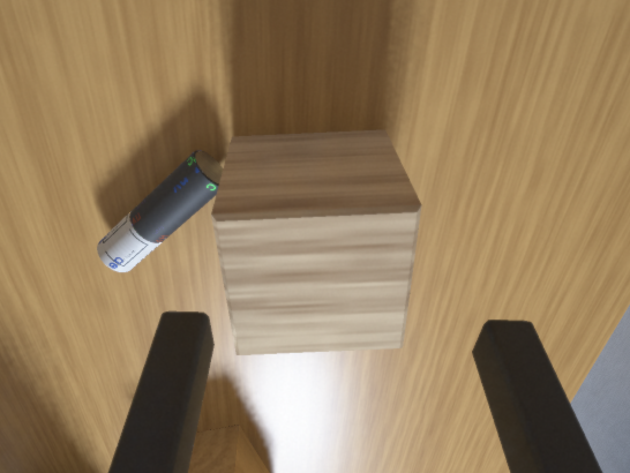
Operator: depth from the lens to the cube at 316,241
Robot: Somewhere near 0.105 m.
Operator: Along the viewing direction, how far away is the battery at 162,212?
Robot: Around 0.137 m.
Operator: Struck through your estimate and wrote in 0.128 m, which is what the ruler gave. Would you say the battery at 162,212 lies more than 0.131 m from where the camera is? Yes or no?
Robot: No
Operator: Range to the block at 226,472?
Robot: The depth is 0.194 m.
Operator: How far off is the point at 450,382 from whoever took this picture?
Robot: It's 0.201 m away.
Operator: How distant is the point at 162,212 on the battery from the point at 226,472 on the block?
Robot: I get 0.128 m.
